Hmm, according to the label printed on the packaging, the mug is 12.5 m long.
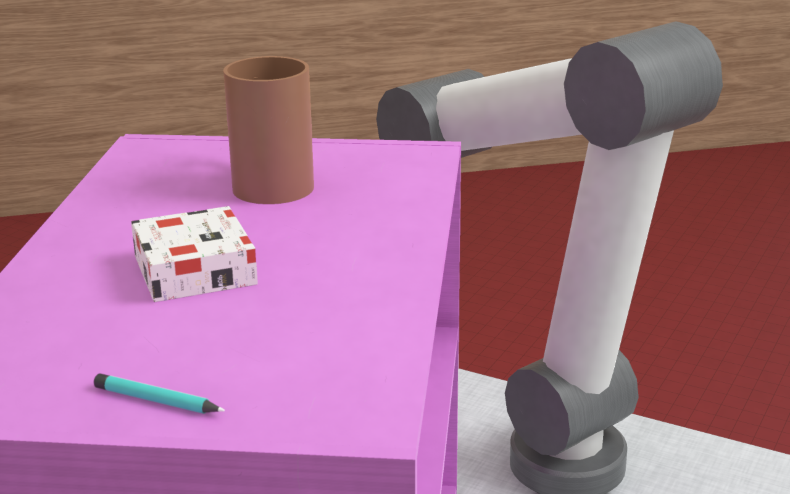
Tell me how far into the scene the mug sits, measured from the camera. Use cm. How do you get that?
12.5 m can't be right, so I'll go by the picture.
True span ≈ 12.5 cm
Opposite edges: (265, 56), (273, 204)
Span in pixels = √((273 - 265)² + (204 - 56)²) = 148 px
Focal length ≈ 1210 px
Distance = focal length · true span / span in pixels = 1210 · 12.5 / 148 = 102.2 cm
